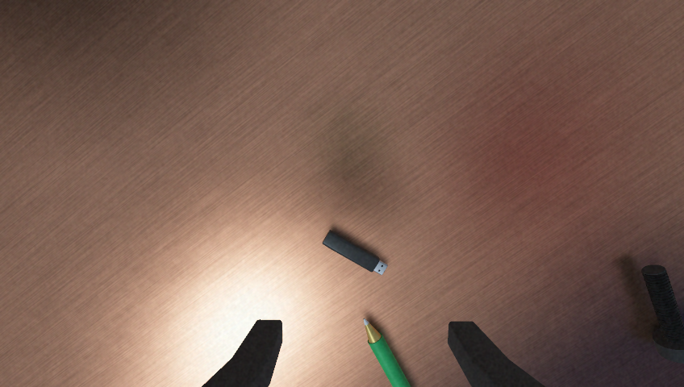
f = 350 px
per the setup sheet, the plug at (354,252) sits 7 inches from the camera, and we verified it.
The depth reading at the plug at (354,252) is 7 inches.
